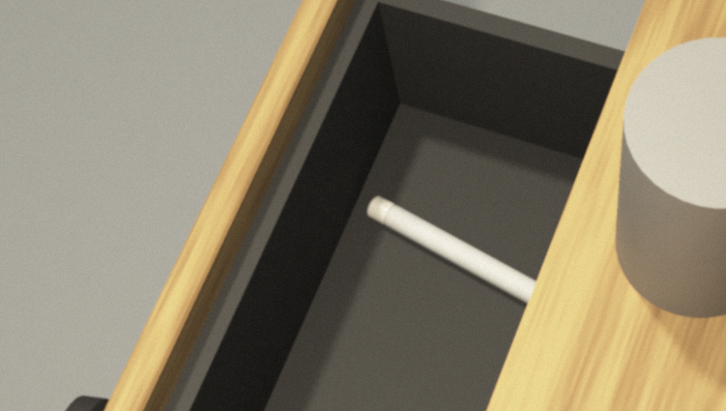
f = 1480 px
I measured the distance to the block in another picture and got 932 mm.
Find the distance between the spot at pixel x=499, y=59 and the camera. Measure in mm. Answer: 545 mm.
